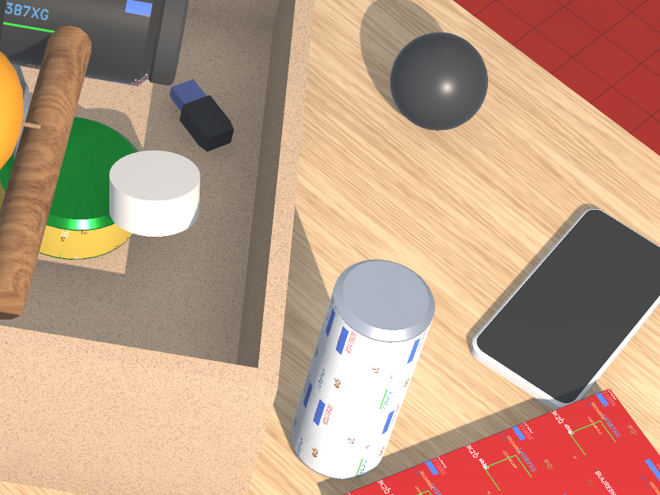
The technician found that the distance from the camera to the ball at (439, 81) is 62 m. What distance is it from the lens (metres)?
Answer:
I think there's been a mix-up: it looks like 1.48 m, not 62 m.
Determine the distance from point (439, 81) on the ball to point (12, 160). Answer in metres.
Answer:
approx 0.26 m
